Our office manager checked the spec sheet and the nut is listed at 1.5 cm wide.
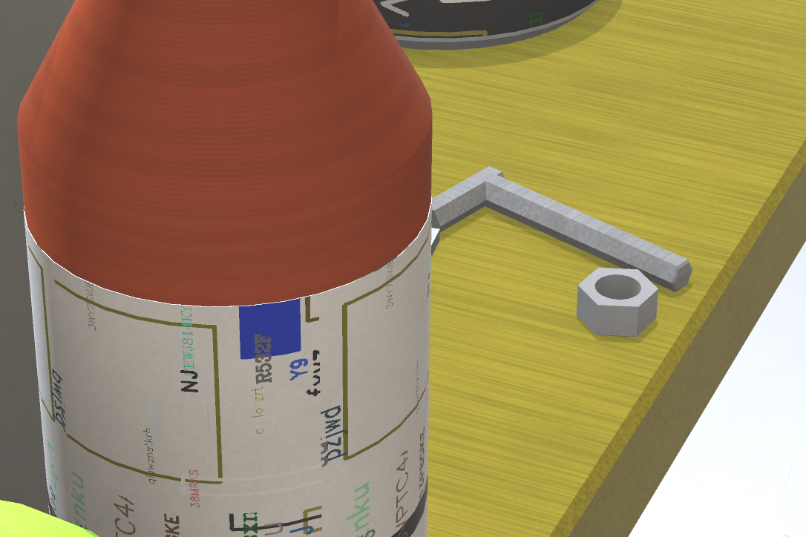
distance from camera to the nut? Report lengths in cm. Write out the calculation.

Physical size = 1.5 cm (from the question)
Endpoints: (577, 300), (657, 304)
Apparent size = sqrt((657 - 577)**2 + (304 - 300)**2) = 80 px
Focal length ~ 2460 px
Distance from the camera = focal length * physical size / apparent size = 2460 * 1.5 / 80 = 46.1 cm
